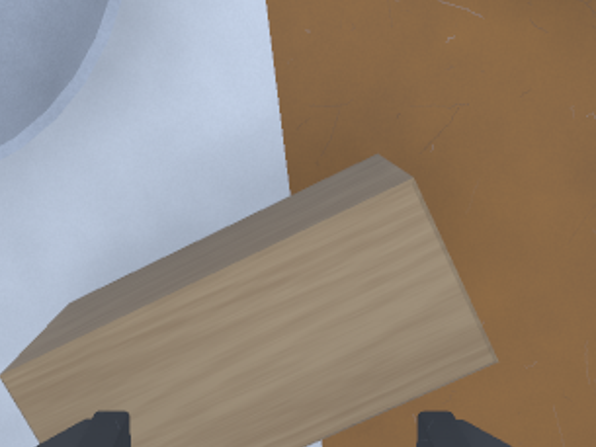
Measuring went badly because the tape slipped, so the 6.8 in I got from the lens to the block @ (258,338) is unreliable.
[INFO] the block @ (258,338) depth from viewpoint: 5.4 in.
